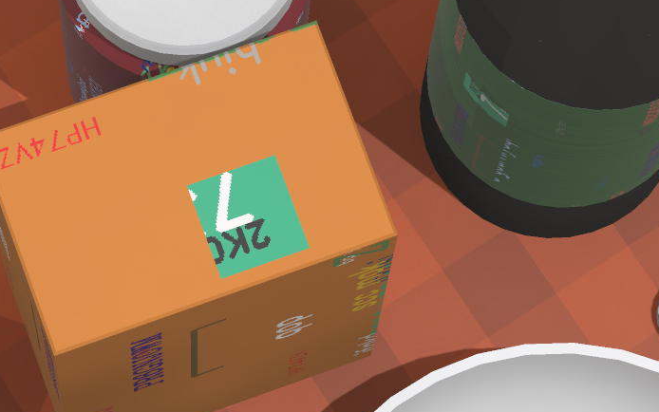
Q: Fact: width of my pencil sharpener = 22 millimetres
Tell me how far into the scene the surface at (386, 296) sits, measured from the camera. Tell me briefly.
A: It's about 1179 millimetres away.
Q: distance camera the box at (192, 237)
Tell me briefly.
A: Maybe 1017 millimetres.
